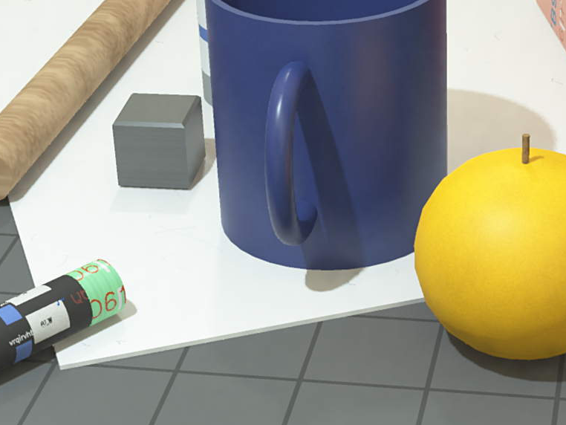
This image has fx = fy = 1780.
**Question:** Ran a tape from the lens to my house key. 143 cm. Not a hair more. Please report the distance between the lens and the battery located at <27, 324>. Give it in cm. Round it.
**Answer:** approximately 62 cm

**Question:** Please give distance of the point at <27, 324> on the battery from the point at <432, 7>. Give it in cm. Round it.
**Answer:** approximately 18 cm

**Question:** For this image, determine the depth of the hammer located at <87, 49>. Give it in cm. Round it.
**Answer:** approximately 81 cm

